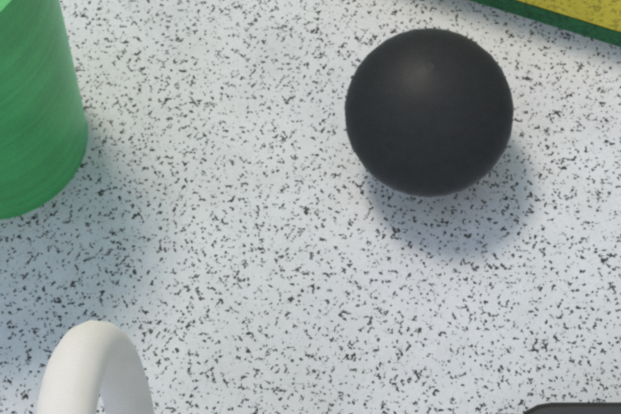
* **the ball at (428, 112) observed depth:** 288 millimeters
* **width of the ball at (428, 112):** 41 millimeters
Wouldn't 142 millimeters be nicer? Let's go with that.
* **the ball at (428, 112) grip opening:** 41 millimeters
